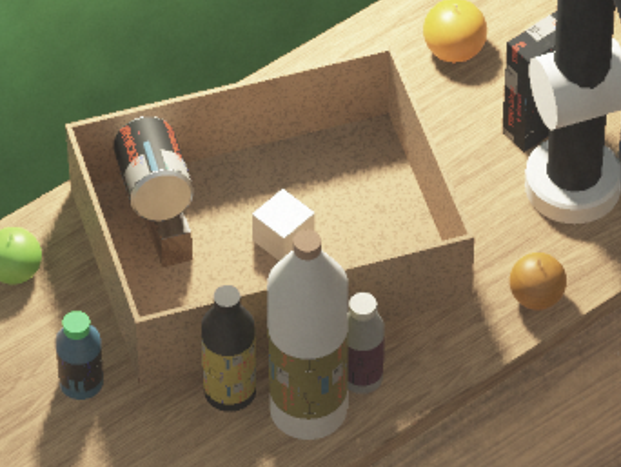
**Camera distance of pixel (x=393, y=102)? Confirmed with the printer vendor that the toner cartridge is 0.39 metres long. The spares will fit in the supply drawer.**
Roughly 4.63 metres from the viewpoint.

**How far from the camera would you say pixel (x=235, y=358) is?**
About 4.33 metres from the camera.

